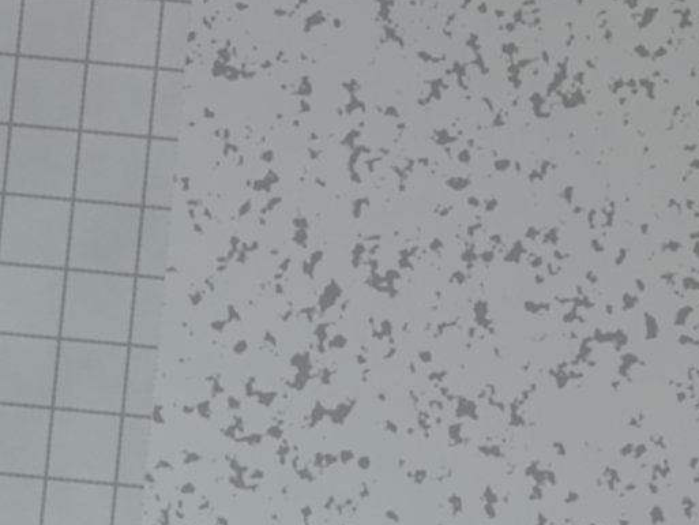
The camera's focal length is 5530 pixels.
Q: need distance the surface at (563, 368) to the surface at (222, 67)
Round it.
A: A string stretched from the surface at (563, 368) to the surface at (222, 67) would measure 0.2 metres.
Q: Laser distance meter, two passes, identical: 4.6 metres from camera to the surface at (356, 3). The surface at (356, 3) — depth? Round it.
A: The surface at (356, 3) is at a depth of 4.6 metres.
